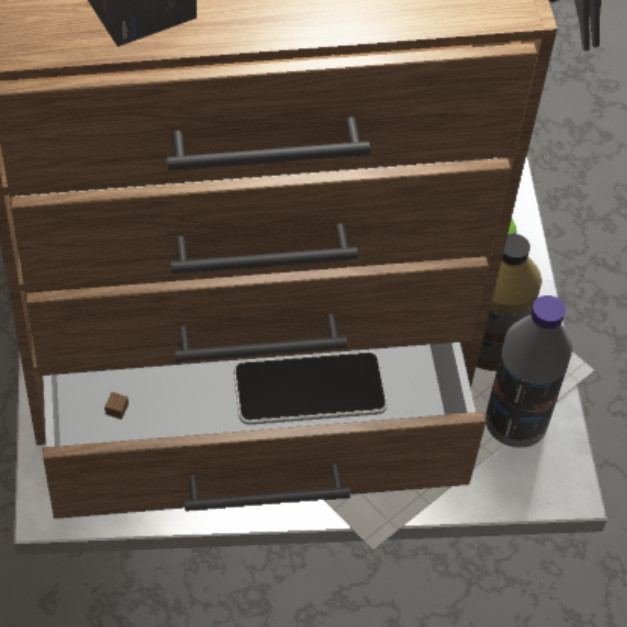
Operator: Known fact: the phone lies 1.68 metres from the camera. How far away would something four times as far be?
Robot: 6.72 metres
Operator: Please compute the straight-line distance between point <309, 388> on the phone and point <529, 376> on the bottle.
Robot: About 0.24 metres
